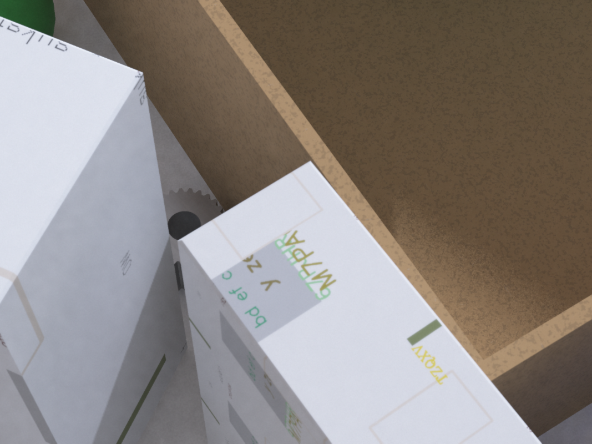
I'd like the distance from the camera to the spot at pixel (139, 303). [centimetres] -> About 35.4 cm
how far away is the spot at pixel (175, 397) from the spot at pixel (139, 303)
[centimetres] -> About 8.2 cm
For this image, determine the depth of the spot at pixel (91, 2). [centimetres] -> About 49.5 cm
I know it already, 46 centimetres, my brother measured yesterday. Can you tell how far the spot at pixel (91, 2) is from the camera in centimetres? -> 46 cm
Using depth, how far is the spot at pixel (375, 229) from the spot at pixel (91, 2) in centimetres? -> About 20.6 cm
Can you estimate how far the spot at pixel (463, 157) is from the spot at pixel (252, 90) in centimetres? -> About 13.2 cm
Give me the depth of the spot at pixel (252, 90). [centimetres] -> About 32.8 cm
